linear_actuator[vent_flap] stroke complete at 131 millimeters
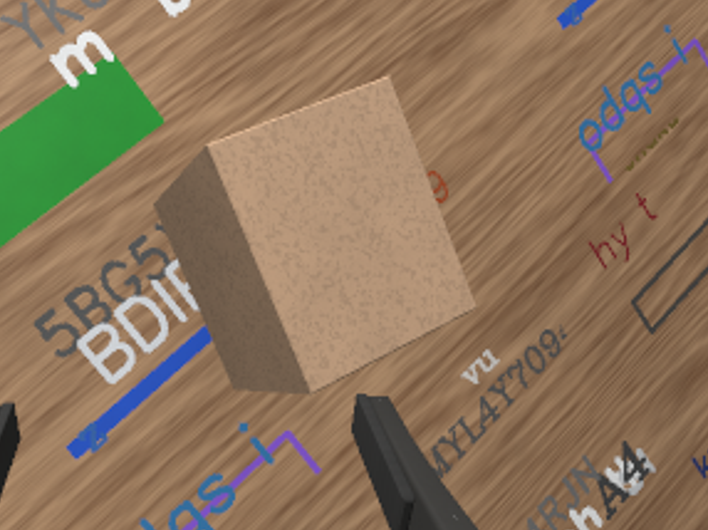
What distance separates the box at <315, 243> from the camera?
about 252 millimeters
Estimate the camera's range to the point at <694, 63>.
about 516 millimeters
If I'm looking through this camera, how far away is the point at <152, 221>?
about 306 millimeters
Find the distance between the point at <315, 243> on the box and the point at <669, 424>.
about 321 millimeters
